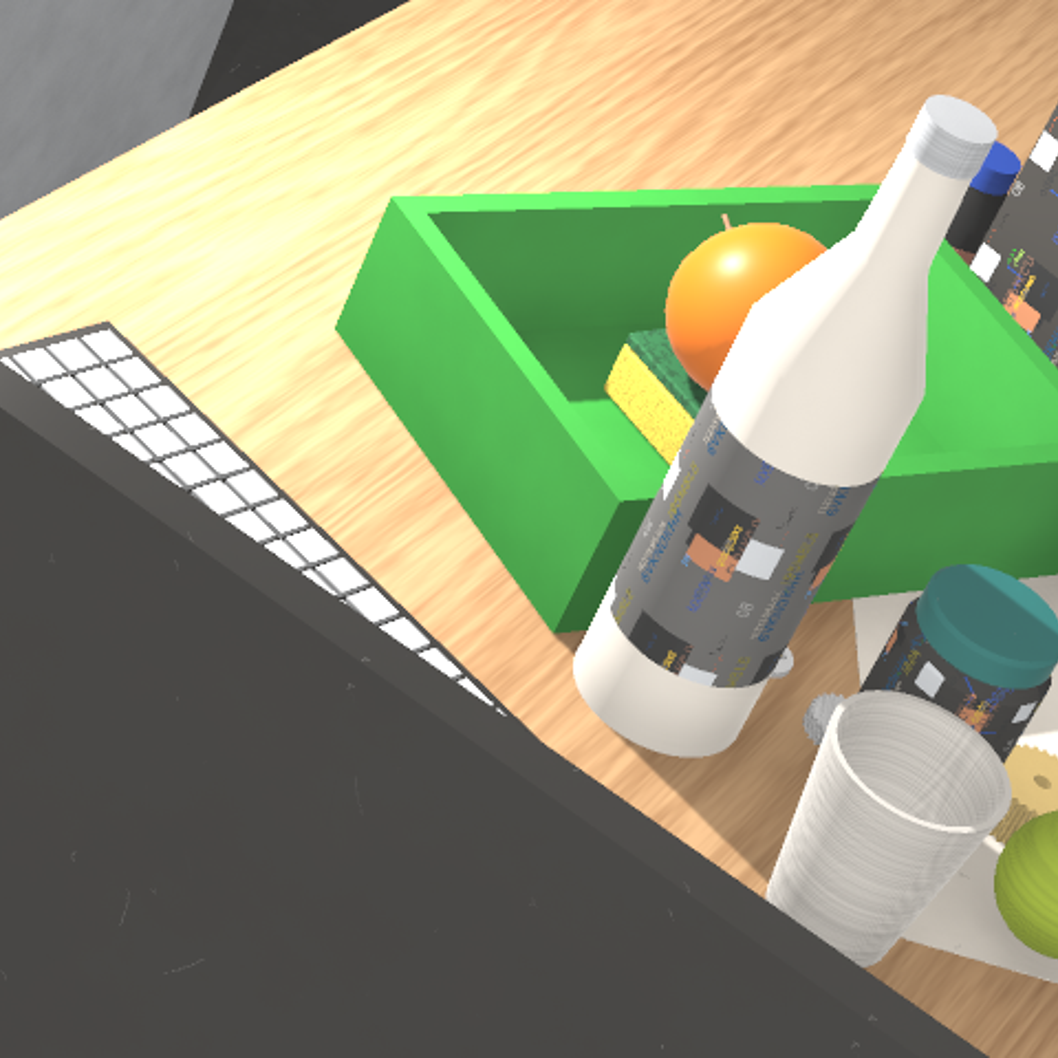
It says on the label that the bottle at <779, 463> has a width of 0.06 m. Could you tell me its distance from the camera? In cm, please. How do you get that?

Actual size = 6.0 cm (from the question)
Endpoints: (717, 379), (884, 465)
Apparent size = √((884 − 717)² + (465 − 379)²) = 188 px
Focal length ≈ 3800 px
Distance from the camera = focal length × actual size / apparent size = 3800 × 6.0 / 188 = 121.3 cm
